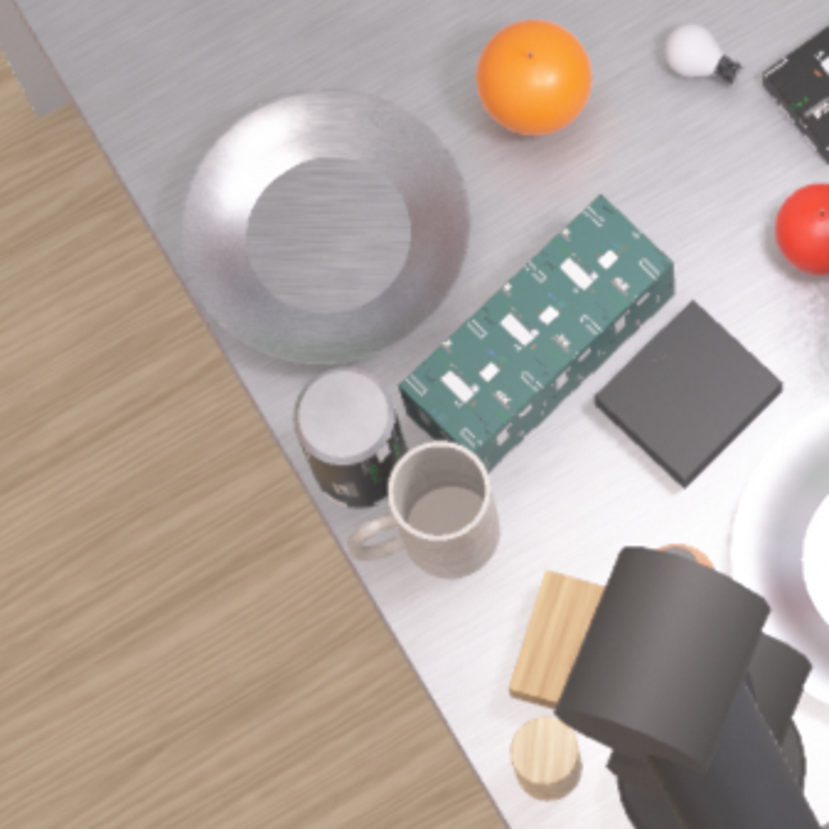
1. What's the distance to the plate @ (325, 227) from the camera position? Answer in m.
2.54
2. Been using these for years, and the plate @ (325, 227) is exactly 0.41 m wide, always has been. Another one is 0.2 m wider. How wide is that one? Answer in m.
0.61
